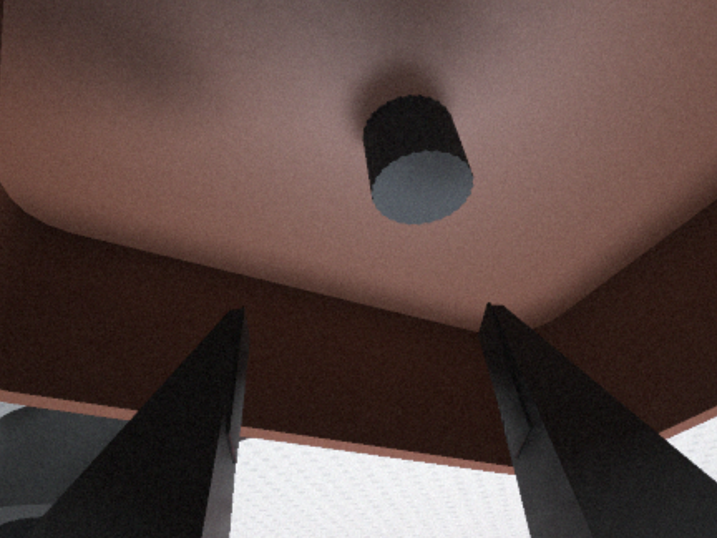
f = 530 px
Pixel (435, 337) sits 0.229 m from the camera.
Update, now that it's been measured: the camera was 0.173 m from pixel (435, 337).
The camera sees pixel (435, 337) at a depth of 0.173 m.
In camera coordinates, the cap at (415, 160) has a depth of 0.098 m.
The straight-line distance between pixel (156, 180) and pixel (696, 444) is 0.29 m.
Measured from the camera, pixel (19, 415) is 0.205 m away.
